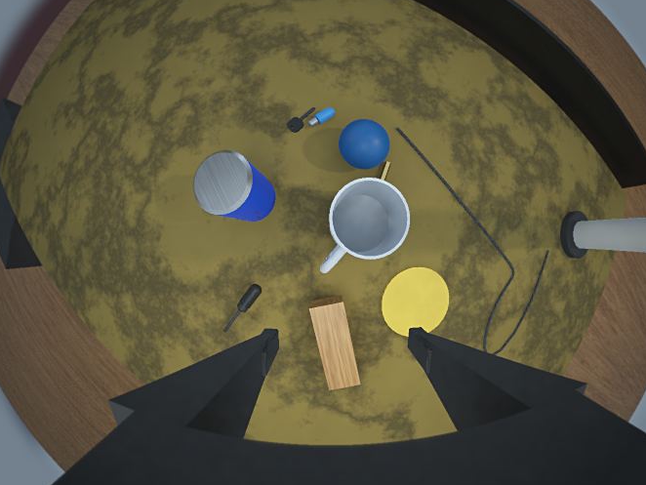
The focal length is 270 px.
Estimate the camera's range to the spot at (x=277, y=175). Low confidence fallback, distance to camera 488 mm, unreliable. 362 mm.
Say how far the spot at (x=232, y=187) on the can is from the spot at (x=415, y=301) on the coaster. 281 mm.
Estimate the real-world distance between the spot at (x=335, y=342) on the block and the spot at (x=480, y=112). 423 mm.
